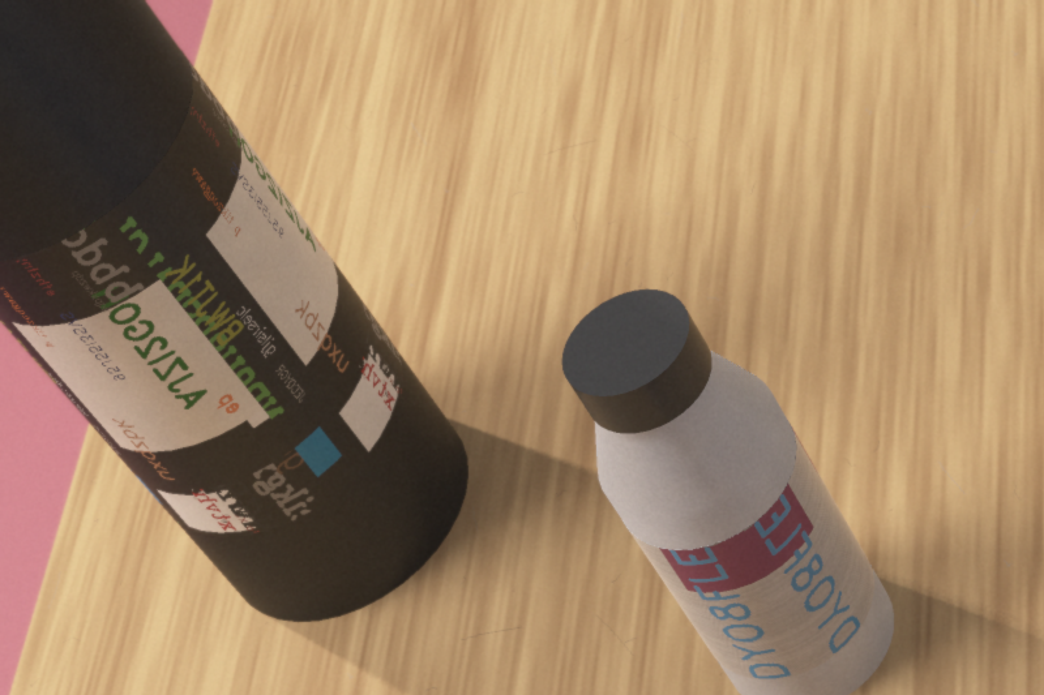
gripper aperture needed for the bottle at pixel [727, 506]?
About 4.3 cm.
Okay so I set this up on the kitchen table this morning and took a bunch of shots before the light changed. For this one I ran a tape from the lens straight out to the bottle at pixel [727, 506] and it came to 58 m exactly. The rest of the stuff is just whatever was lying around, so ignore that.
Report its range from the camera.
I think there's been a mix-up: it looks like 58 cm, not 58 m.
